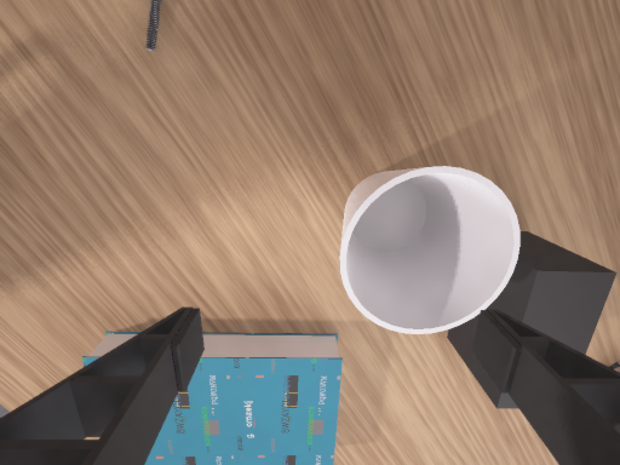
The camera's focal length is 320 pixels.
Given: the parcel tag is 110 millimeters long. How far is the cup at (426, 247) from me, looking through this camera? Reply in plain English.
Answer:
I'd say 215 millimeters.
